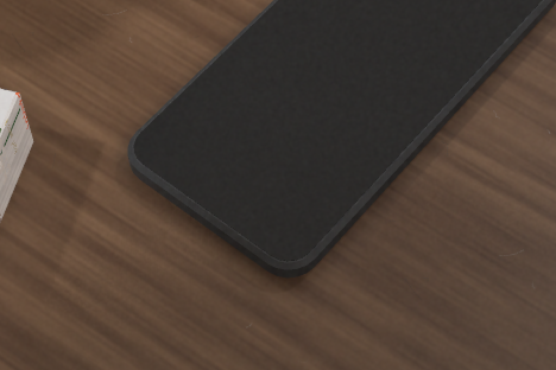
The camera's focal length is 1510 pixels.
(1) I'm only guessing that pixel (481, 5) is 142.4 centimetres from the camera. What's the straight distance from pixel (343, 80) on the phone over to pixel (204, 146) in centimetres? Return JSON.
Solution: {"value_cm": 4.9}
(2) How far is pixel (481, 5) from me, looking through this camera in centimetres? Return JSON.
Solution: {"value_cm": 48.4}
